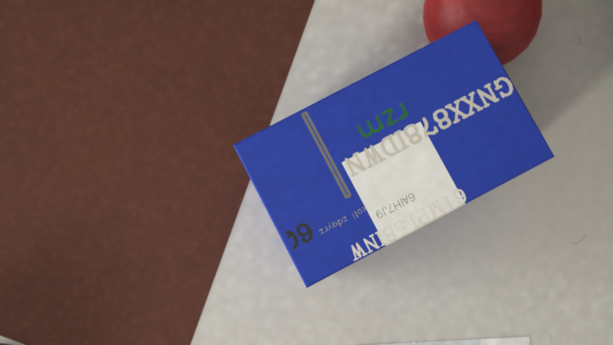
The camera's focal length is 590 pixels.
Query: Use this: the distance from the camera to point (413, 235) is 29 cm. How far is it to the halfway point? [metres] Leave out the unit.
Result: 0.145
